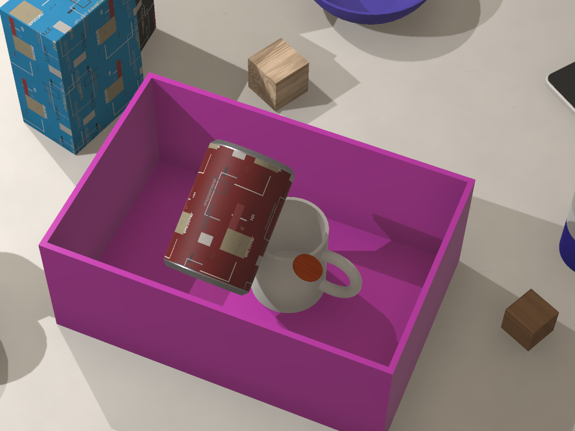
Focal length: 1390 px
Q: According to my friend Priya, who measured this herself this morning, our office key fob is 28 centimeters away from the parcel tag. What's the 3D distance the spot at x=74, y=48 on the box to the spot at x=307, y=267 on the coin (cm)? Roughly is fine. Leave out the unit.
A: 29
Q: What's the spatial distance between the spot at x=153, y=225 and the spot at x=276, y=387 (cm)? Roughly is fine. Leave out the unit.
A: 22
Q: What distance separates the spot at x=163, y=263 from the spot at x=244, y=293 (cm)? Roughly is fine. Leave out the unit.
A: 15
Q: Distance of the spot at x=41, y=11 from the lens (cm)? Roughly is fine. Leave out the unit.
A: 121
